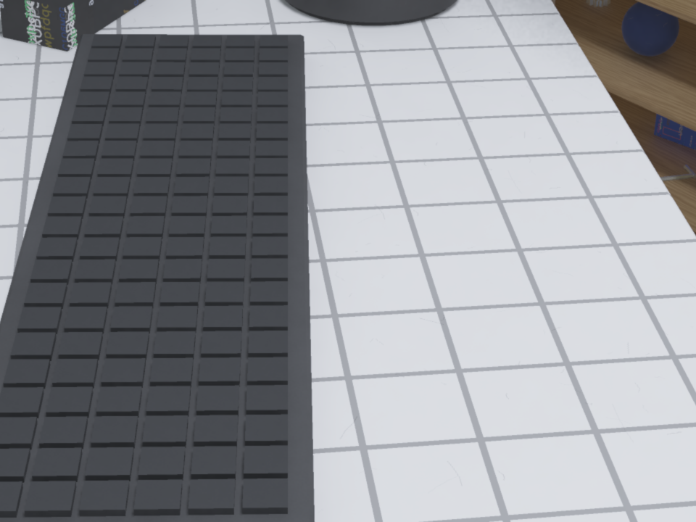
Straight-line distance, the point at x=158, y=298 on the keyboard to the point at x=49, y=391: 76 millimetres.
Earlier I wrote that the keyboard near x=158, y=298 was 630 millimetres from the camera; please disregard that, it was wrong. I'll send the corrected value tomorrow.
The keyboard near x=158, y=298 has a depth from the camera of 673 millimetres.
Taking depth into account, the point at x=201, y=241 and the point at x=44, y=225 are 73 millimetres apart.
